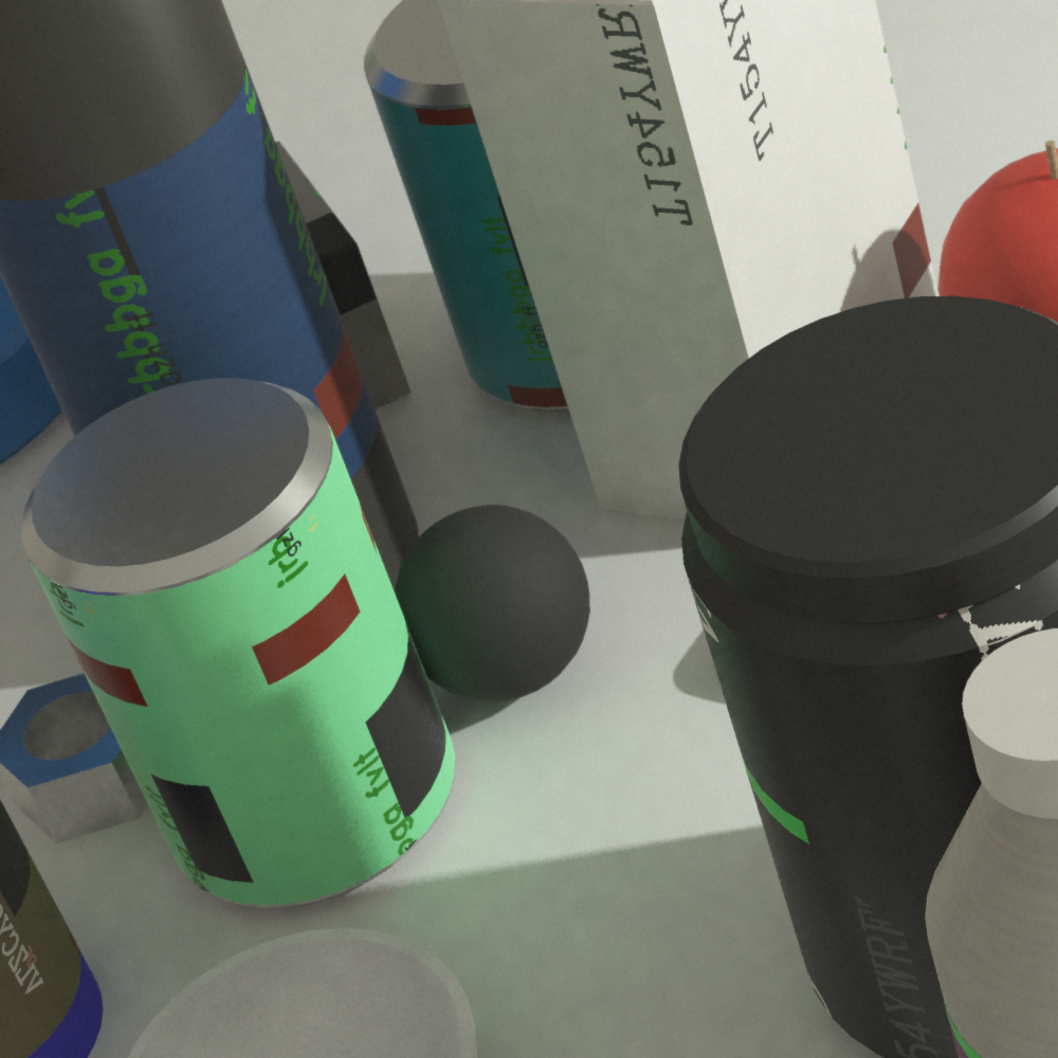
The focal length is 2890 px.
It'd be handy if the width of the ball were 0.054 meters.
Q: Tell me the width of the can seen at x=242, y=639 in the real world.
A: 0.072 meters
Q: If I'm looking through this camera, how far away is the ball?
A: 0.698 meters
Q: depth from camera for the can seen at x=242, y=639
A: 0.638 meters
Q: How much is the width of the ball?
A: 0.046 meters
